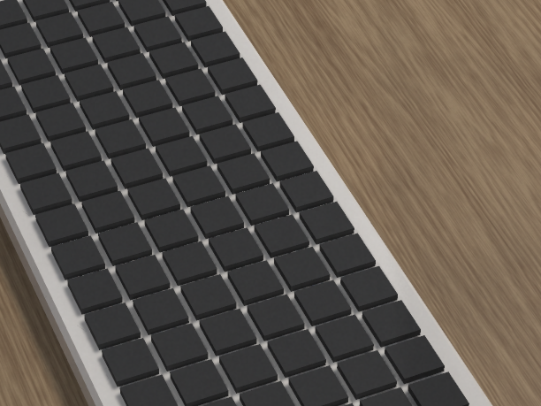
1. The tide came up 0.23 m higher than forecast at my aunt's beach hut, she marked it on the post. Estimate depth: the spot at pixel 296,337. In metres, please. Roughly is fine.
0.69 m.
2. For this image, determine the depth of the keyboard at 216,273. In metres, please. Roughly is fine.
0.72 m.
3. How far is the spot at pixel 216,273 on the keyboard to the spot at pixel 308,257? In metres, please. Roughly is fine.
0.04 m.
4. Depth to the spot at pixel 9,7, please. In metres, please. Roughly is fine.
0.83 m.
